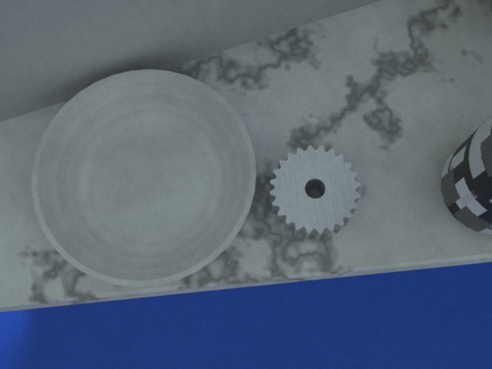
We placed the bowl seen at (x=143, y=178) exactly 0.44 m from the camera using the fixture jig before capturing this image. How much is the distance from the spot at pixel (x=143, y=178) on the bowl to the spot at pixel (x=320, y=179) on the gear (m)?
Approx. 0.129 meters
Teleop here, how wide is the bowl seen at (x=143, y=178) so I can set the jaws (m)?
Approx. 0.153 meters
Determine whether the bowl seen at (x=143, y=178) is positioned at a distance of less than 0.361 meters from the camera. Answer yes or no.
No
